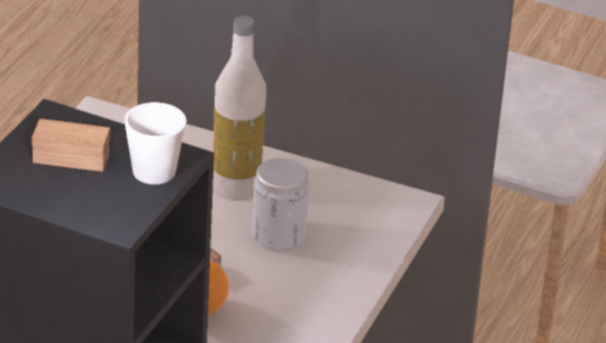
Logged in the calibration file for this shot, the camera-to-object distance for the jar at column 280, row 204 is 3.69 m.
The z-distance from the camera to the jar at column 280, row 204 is 3.69 m.
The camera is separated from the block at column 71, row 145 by 3.28 m.
